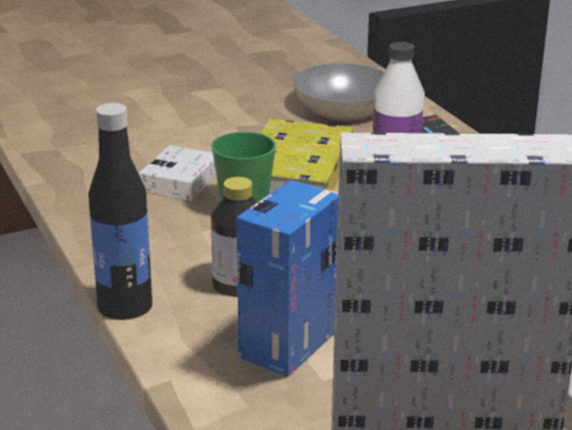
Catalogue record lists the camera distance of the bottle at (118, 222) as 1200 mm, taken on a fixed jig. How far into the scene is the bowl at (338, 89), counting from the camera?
It's 1789 mm away.

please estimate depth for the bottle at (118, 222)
Depth: 1200 mm.

